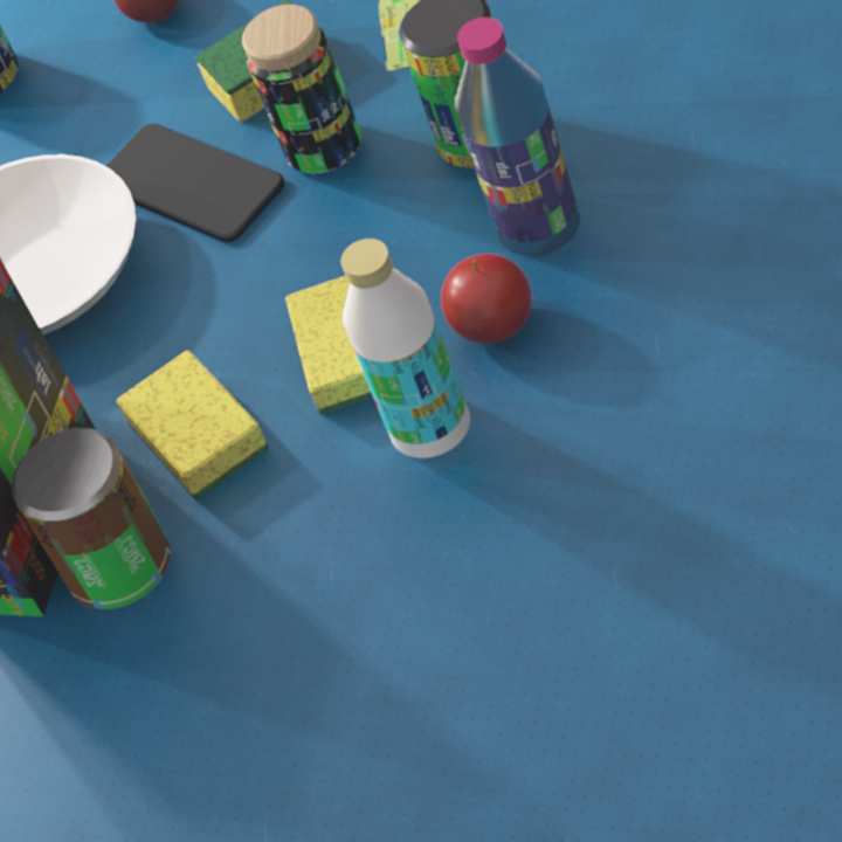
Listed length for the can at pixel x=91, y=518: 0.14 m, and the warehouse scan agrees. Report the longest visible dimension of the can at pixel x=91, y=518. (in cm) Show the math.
Actual size = 14.0 cm (from the question)
No estimate is needed, so the answer is 14.0 cm.
